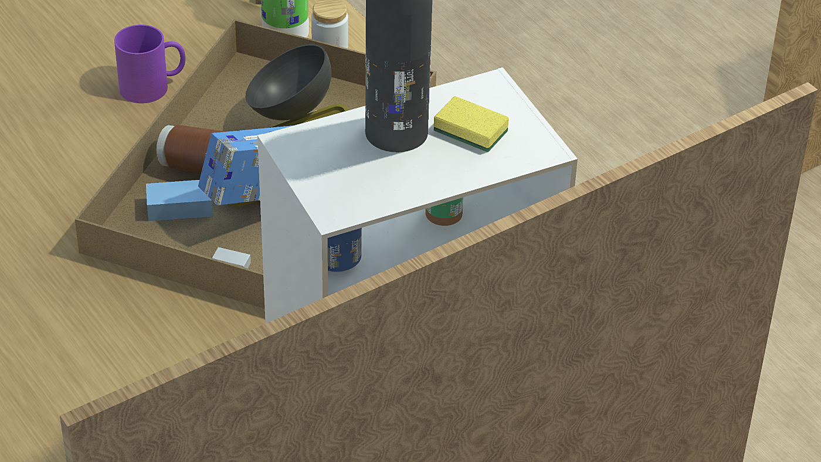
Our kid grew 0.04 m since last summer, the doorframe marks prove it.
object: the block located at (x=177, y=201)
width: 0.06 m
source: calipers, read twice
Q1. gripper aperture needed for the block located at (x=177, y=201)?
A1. 0.06 m

